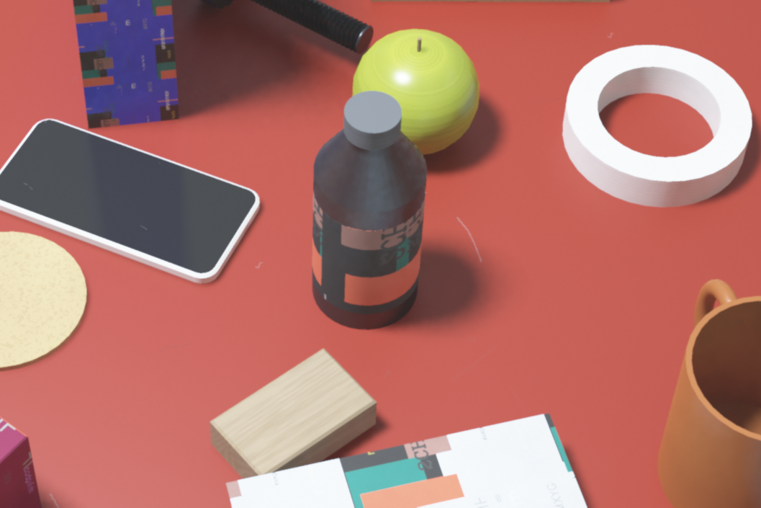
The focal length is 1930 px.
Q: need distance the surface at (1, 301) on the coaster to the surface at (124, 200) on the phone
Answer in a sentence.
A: A straight line from the surface at (1, 301) on the coaster to the surface at (124, 200) on the phone would be 3.8 inches long.
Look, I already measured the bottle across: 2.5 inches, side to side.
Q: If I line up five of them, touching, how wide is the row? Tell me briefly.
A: Going by the figure you gave, it's 12.5 inches.
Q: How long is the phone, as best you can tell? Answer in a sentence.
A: The span of the phone along its longest direction is 6.4 inches.
